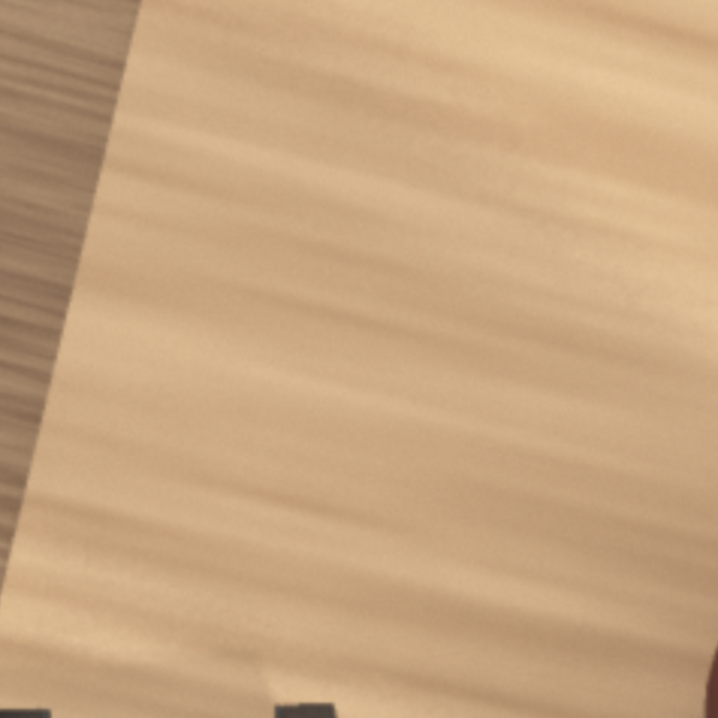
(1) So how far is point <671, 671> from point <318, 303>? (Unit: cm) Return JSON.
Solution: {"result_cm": 7}
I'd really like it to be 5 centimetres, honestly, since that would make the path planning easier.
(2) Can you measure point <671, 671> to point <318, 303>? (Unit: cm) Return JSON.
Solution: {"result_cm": 7}
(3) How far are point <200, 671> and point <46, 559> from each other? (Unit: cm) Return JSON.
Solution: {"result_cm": 2.5}
